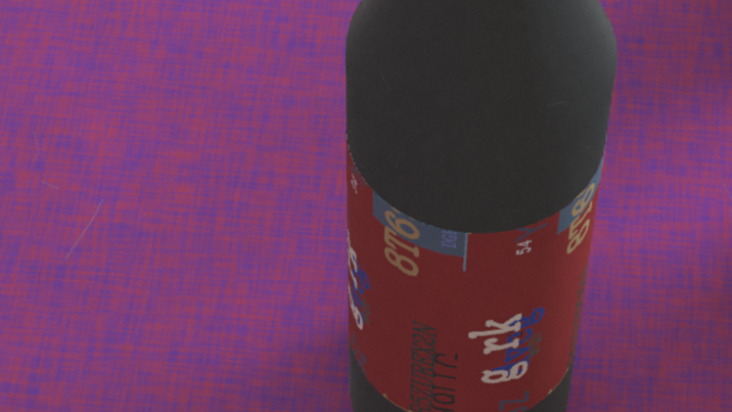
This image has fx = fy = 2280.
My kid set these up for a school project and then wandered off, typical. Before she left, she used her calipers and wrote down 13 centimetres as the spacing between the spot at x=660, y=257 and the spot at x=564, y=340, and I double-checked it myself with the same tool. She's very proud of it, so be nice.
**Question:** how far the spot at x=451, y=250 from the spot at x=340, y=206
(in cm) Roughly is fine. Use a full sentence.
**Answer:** Going straight from the spot at x=451, y=250 to the spot at x=340, y=206 covers 22 centimetres.

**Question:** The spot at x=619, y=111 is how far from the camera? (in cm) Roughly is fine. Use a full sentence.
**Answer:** Measured from the camera, the spot at x=619, y=111 is 101 centimetres away.

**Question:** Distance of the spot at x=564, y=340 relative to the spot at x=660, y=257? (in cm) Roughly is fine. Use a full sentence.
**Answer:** The spot at x=660, y=257 and the spot at x=564, y=340 are 13 centimetres apart.

